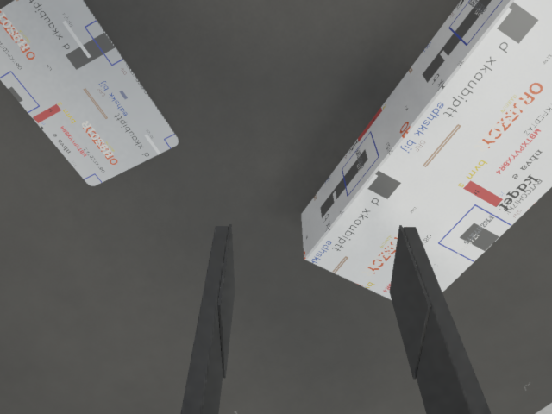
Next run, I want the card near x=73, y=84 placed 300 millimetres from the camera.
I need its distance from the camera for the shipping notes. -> 234 millimetres
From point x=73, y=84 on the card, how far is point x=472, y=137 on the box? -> 172 millimetres
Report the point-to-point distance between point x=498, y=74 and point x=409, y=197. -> 59 millimetres
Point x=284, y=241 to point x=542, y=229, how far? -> 137 millimetres
